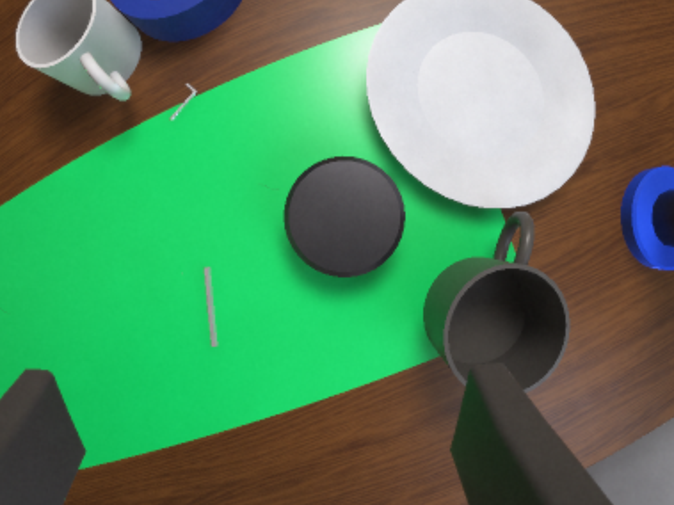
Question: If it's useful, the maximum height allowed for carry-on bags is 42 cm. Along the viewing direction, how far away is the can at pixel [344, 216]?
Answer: Its depth is about 31.4 cm.

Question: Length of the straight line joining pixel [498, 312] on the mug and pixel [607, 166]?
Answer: Looks like 16 cm.

